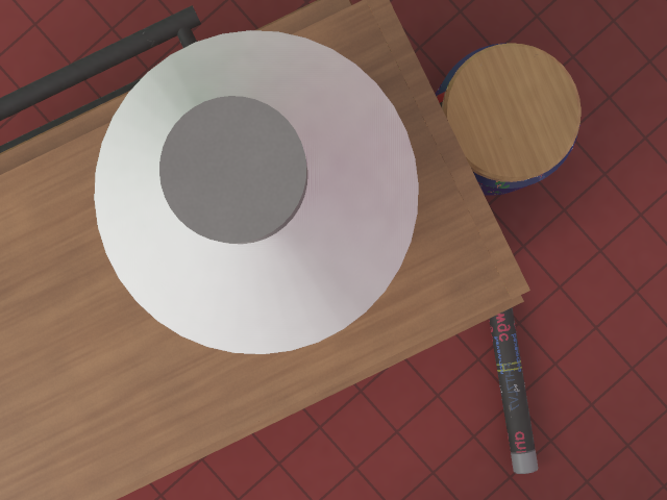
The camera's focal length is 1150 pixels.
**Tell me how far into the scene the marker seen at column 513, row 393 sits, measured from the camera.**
Approx. 75.3 centimetres

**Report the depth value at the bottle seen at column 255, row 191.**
Approx. 23.5 centimetres

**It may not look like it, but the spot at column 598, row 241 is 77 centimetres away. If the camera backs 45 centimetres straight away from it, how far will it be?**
122 centimetres

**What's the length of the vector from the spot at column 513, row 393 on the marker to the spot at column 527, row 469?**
Approx. 5 centimetres

